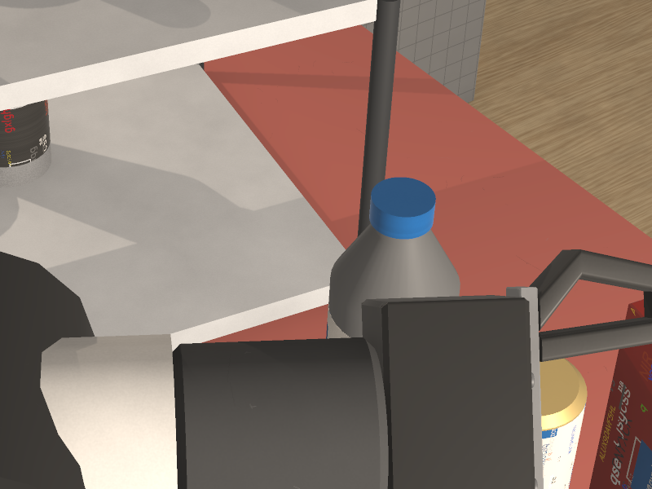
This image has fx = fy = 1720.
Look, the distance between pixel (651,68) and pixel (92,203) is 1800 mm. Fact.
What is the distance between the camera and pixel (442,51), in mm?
2641
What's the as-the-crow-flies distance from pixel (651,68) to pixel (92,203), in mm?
1800
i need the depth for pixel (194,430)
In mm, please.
631
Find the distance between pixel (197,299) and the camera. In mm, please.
1155
